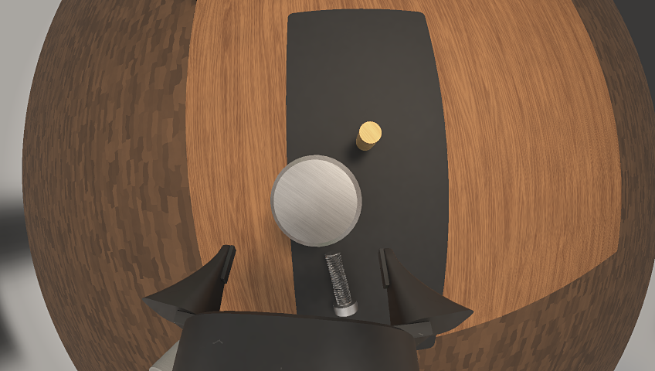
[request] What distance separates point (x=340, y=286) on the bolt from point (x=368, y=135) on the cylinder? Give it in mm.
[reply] approx 178 mm
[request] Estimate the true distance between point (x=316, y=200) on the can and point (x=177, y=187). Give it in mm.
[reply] approx 1216 mm
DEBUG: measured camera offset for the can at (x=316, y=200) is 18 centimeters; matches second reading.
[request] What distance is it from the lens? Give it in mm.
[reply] I'll go with the given 180 mm.
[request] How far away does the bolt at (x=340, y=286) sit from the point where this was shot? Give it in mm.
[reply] The camera is 265 mm from the bolt at (x=340, y=286).
